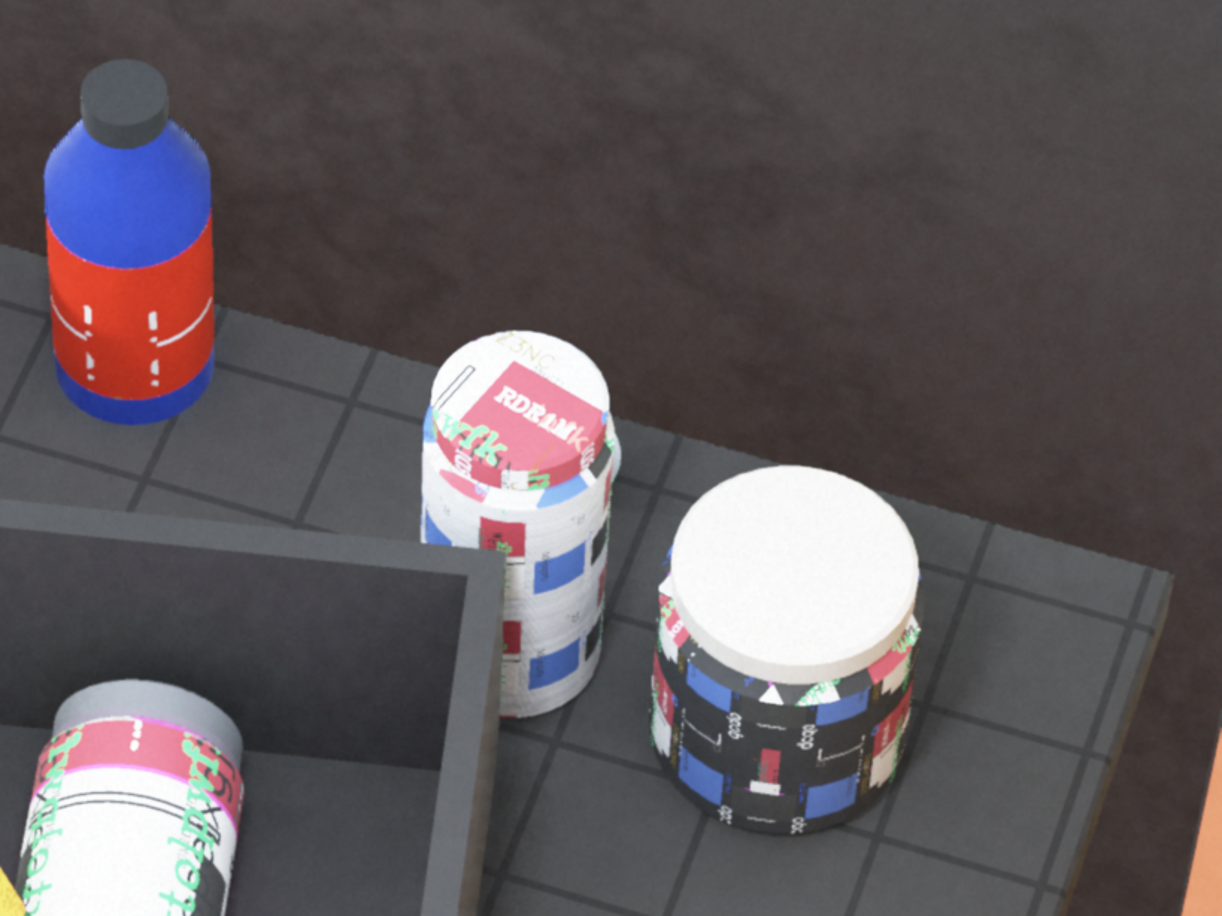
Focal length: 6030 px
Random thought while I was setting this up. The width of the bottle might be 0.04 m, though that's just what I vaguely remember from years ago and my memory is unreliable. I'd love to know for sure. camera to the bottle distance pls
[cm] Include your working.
Actual size ≈ 5.7 cm
Edges: (48, 245), (211, 238)
Apparent size = sqrt((211 - 48)^2 + (245 - 238)^2) = 163 px
Depth = focal length * actual size / apparent size = 6030 * 5.7 / 163 = 210.9 cm
